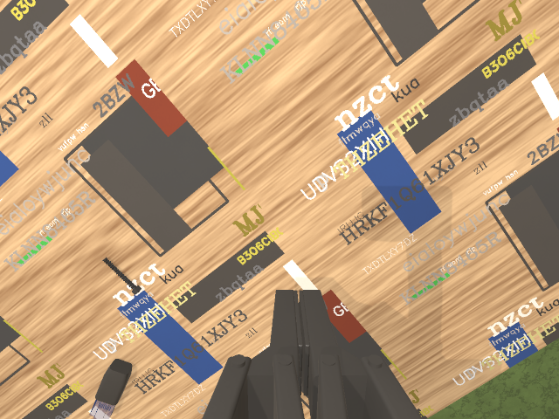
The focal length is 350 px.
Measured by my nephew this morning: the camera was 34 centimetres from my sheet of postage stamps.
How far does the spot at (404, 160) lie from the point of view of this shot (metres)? I'd say 0.181 metres.
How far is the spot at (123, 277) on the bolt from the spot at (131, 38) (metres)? I'd say 0.122 metres.
